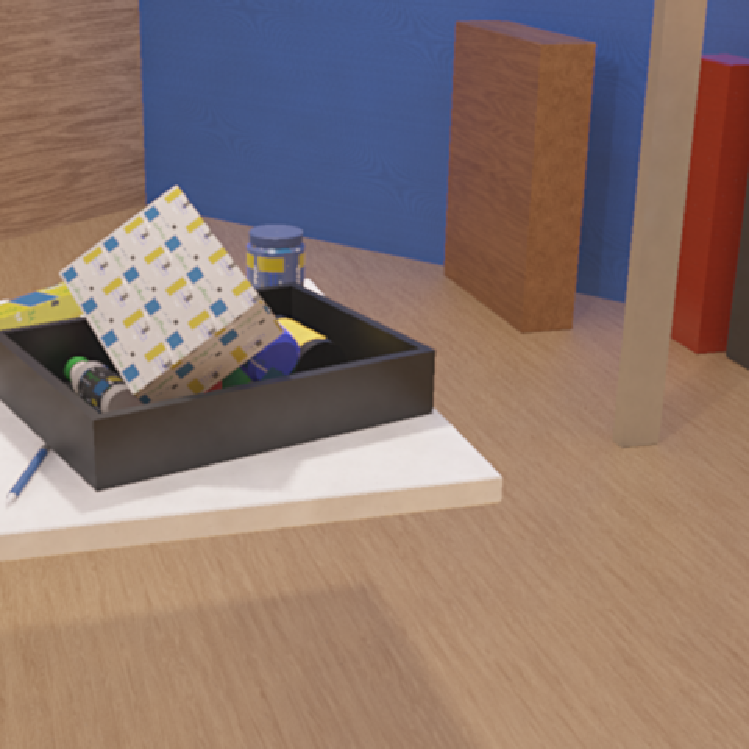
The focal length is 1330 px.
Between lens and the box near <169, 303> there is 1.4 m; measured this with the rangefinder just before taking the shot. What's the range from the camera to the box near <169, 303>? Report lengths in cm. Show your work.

Depth = 140.0 cm (your figure)
So the depth is 140.0 cm.
